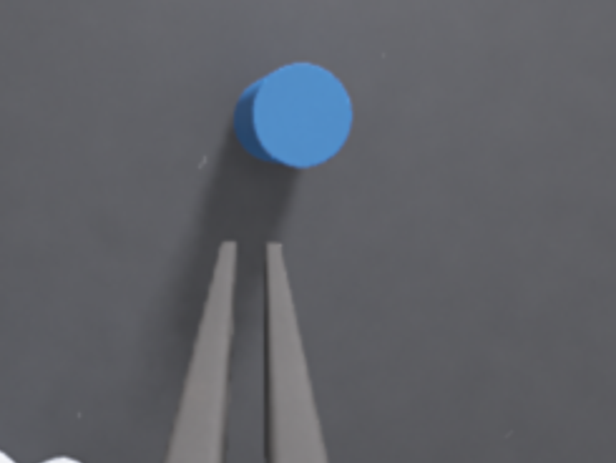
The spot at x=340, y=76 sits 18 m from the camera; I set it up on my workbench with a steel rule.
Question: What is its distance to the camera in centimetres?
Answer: It looks closer to 17.8 cm, so I'd double-check that 18 m.

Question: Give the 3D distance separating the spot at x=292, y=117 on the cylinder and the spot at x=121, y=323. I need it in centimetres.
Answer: about 9.4 cm

